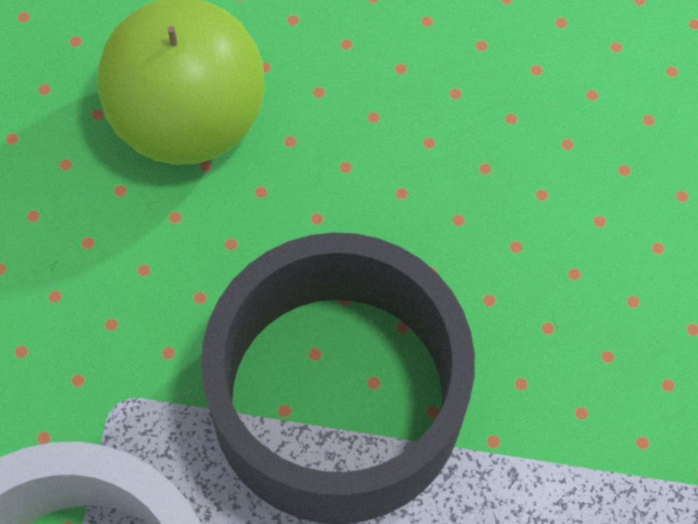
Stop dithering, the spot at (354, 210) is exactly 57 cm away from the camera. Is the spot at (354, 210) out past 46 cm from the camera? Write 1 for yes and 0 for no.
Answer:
1
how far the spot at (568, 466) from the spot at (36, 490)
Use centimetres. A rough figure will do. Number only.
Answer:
19
